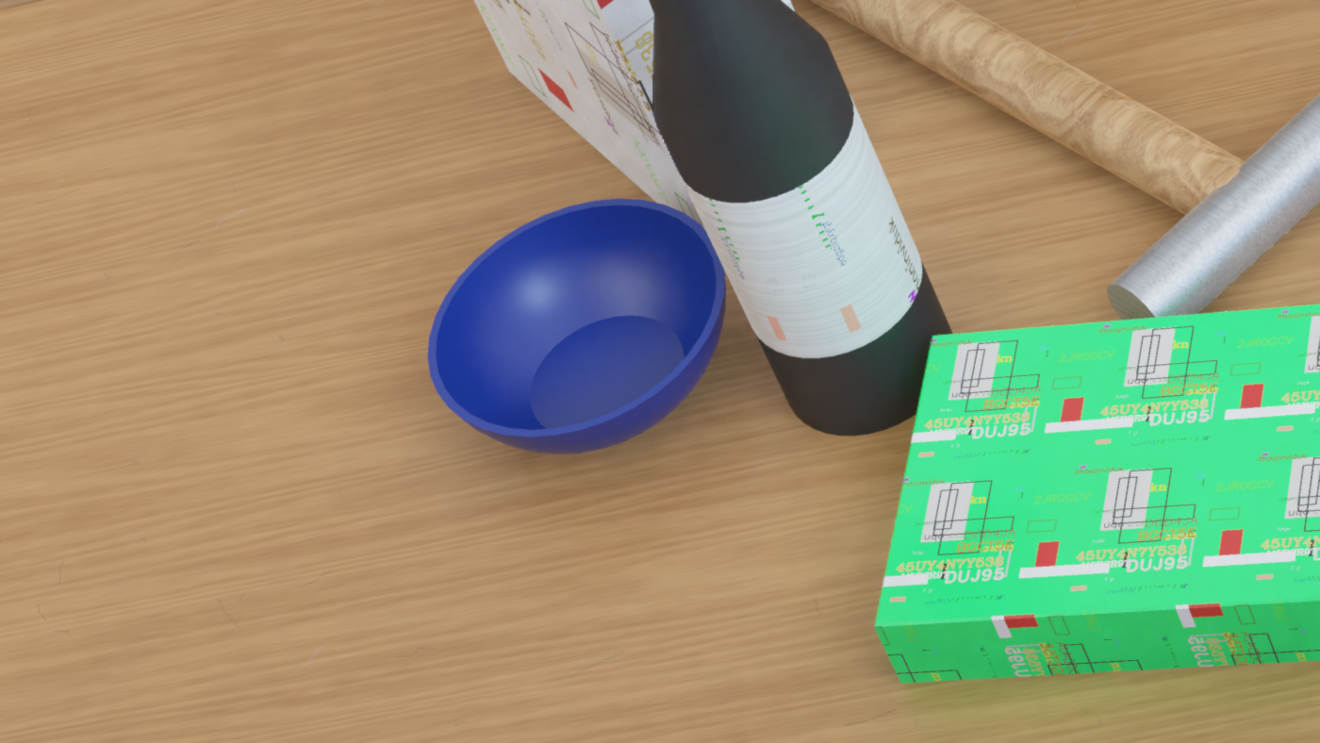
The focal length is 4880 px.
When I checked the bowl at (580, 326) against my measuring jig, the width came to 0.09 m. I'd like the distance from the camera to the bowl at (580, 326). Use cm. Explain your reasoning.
Actual size ≈ 9.0 cm, as given
Edges: (440, 396), (720, 263)
Size in pixels = √((720 − 440)² + (396 − 263)²) = 310 px
Depth = focal length × actual size / size in pixels = 4880 × 9.0 / 310 = 141.7 cm
